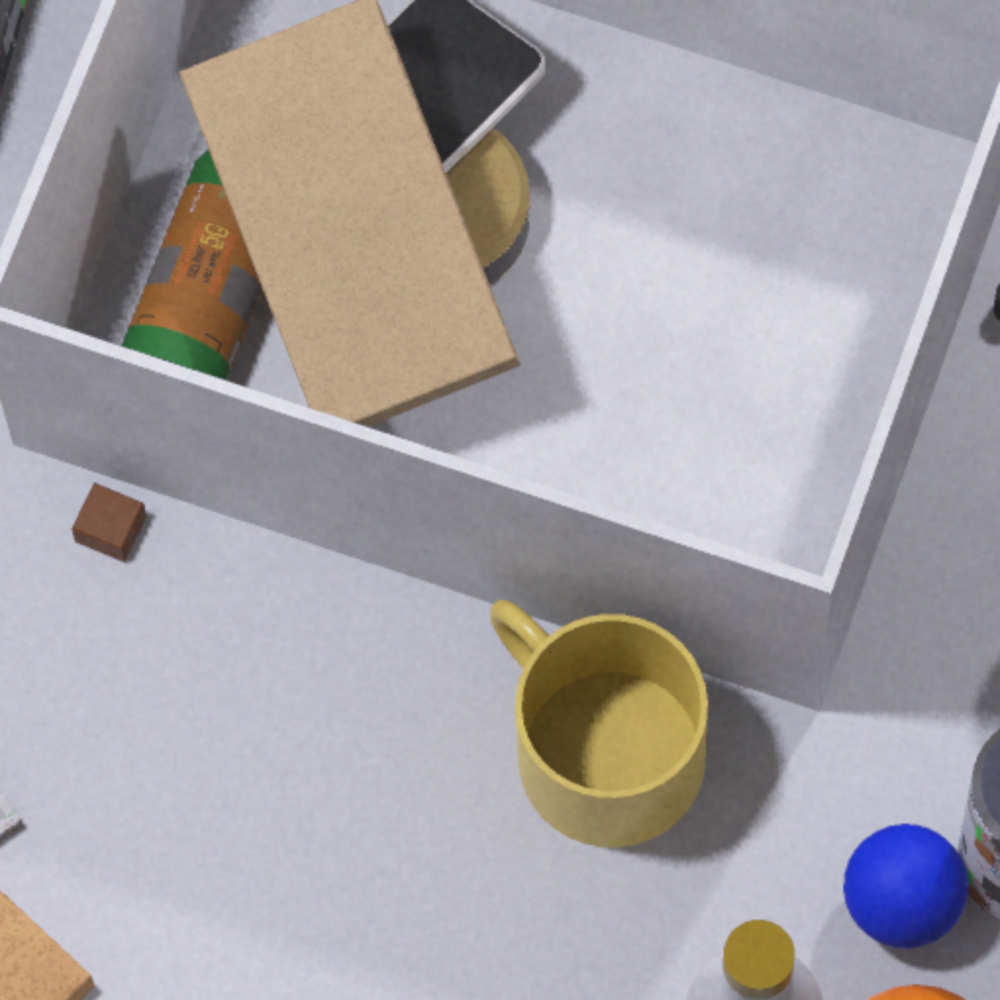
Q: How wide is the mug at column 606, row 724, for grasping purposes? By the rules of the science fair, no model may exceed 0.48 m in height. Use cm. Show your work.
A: Distance: about 267.9 cm
Endpoints: (516, 732), (706, 696)
Size in pixels = sqrt((706 - 516)^2 + (732 - 696)^2) = 193 px
Focal length: about 5820 px
Real size = distance * size in pixels / focal length = 267.9 * 193 / 5820 = 8.9 cm
